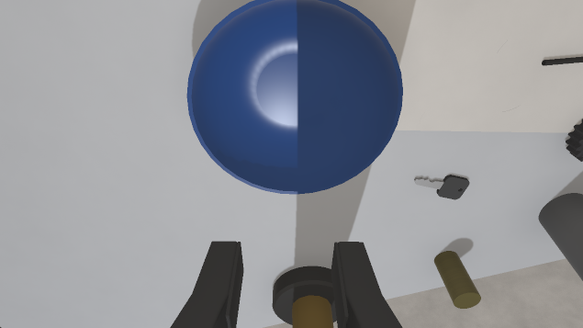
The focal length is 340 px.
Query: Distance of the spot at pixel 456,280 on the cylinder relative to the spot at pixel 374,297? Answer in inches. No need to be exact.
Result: about 11 inches
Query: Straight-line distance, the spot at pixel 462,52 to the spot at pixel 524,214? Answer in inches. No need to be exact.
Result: about 8 inches
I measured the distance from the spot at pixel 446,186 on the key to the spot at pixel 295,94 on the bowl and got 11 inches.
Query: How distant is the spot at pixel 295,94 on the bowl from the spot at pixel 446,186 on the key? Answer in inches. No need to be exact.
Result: 11 inches
